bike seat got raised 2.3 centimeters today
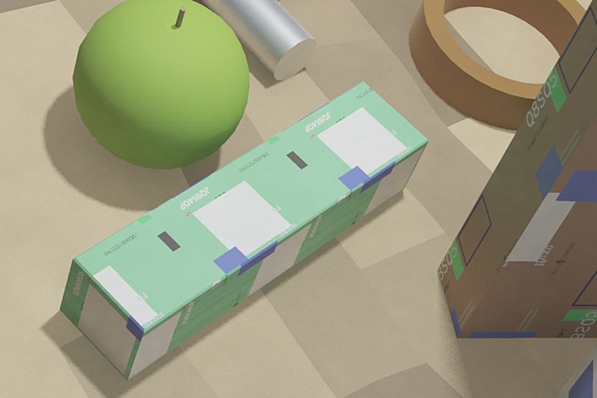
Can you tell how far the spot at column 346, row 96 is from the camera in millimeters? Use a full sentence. The spot at column 346, row 96 sits 691mm from the camera.
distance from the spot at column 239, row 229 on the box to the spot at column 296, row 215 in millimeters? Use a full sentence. A straight line from the spot at column 239, row 229 on the box to the spot at column 296, row 215 would be 27mm long.
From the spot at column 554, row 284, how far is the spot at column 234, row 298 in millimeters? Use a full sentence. Taking depth into account, the spot at column 554, row 284 and the spot at column 234, row 298 are 136mm apart.
